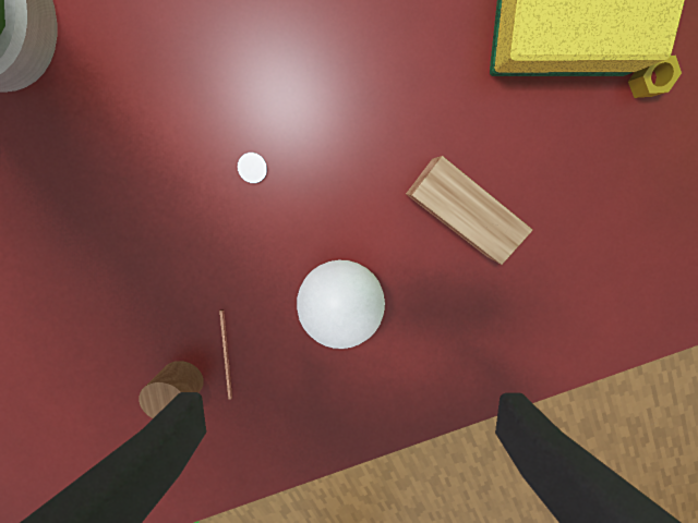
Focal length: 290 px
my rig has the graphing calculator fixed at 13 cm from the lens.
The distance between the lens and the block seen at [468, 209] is 18 cm.
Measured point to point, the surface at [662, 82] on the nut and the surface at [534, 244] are 12 cm apart.
